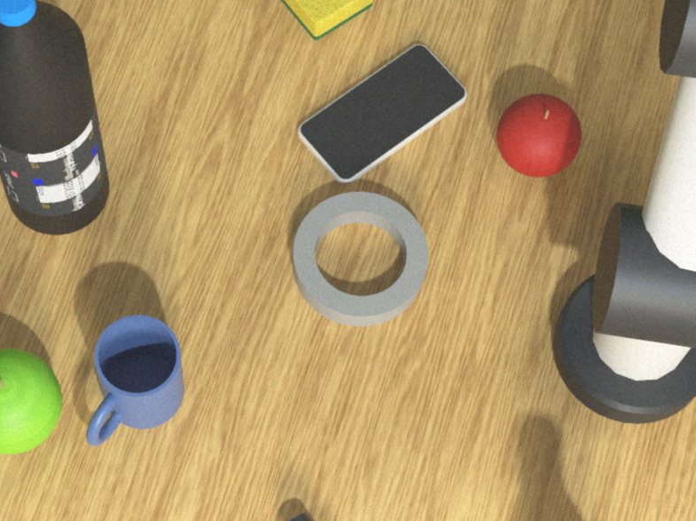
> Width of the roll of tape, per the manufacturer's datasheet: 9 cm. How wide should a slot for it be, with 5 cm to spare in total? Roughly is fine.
14 cm.
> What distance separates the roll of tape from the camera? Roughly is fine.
111 cm.
